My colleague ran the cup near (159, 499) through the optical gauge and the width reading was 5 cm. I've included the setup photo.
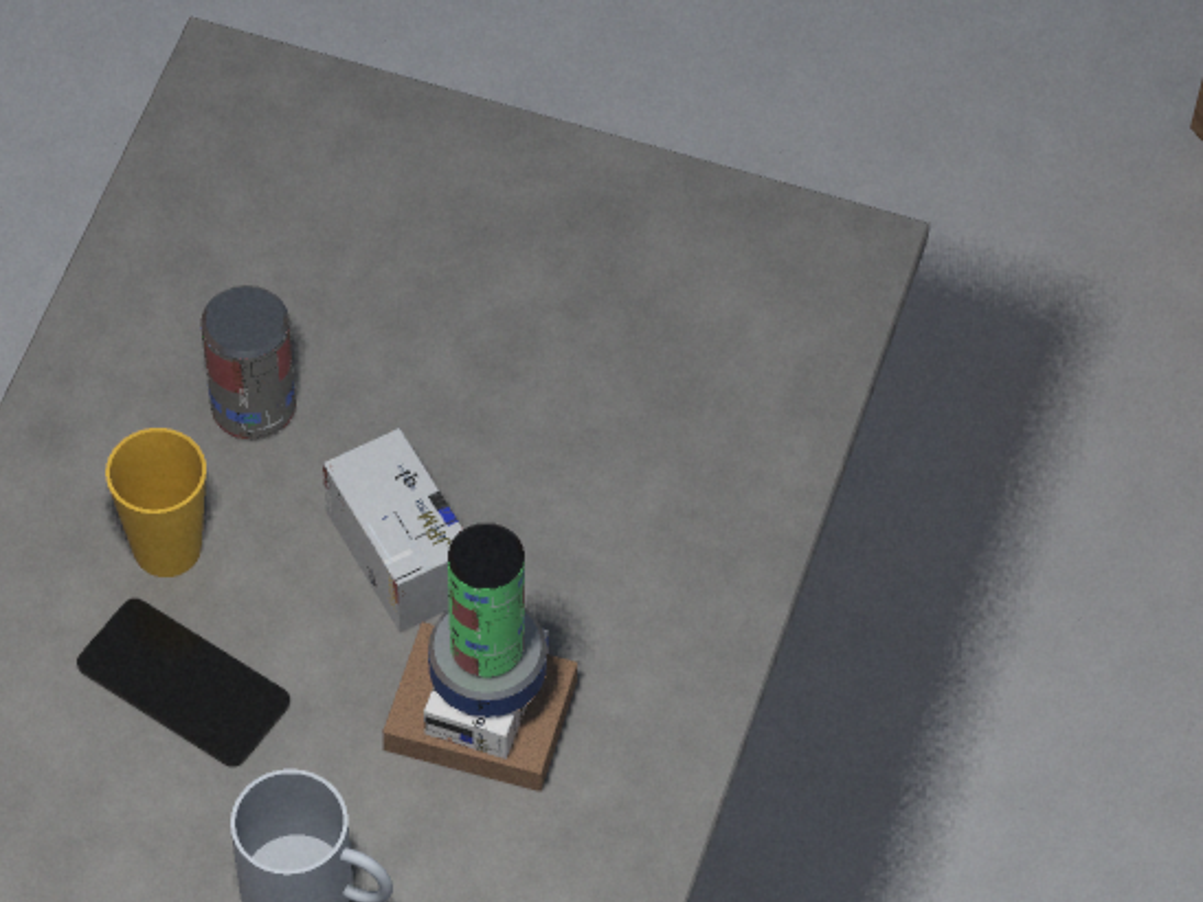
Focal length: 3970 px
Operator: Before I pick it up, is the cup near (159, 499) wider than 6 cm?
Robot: no
